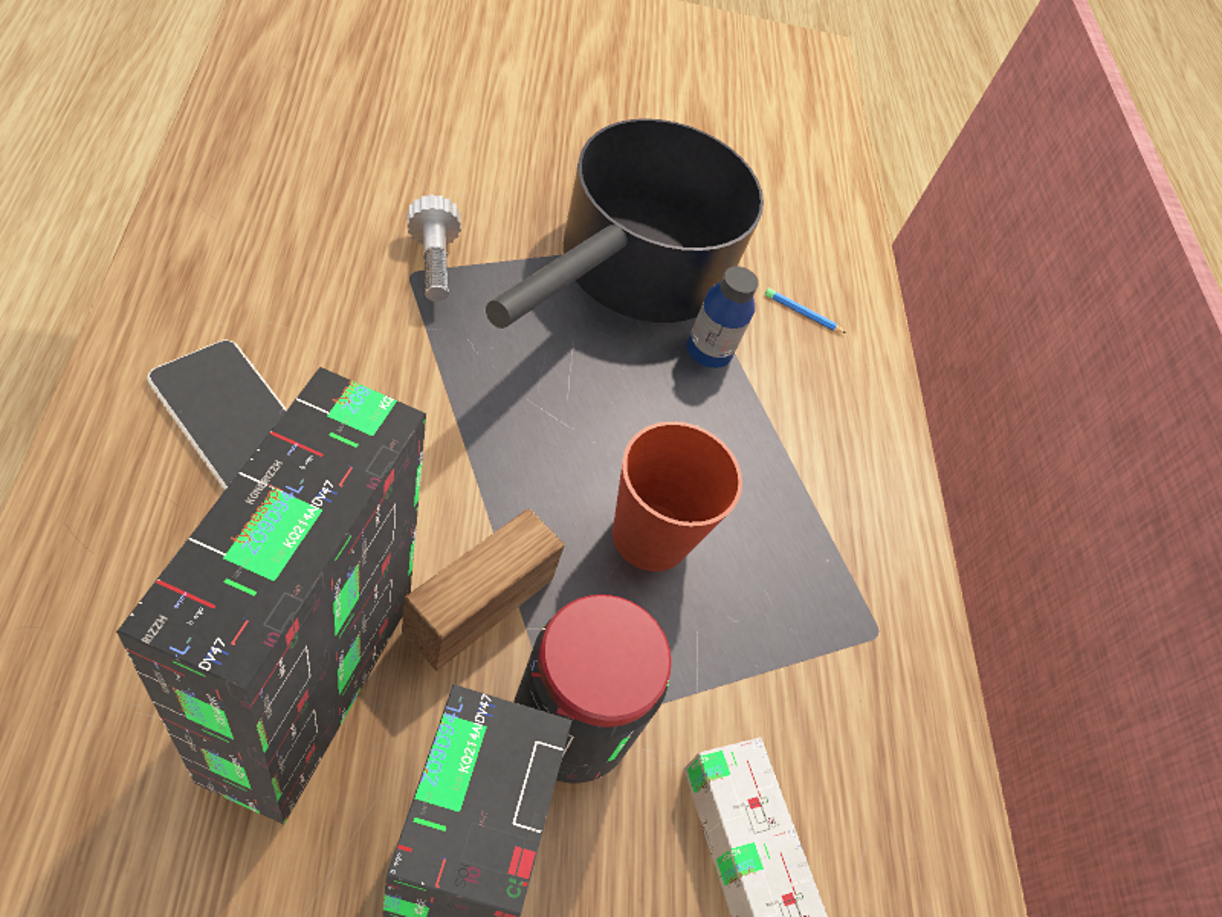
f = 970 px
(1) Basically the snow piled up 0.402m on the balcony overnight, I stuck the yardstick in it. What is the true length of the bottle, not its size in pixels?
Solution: 0.094m
